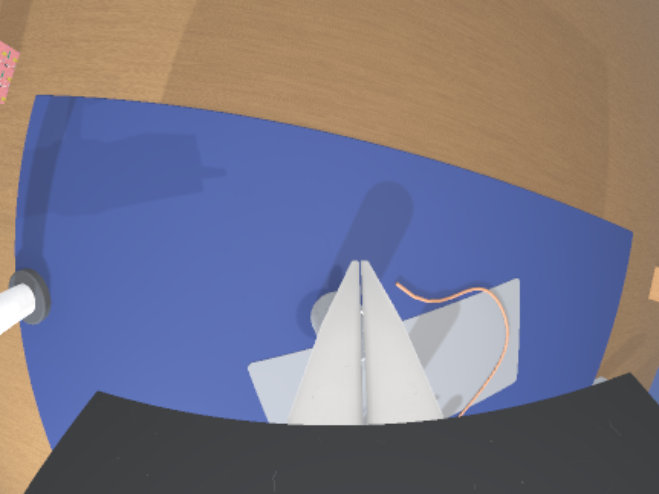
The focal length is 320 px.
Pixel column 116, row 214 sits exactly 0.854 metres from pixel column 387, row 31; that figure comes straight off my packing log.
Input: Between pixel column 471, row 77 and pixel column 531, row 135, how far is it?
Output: I get 0.315 metres.
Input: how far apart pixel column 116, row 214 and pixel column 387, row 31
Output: No need to estimate: it's 0.854 metres.
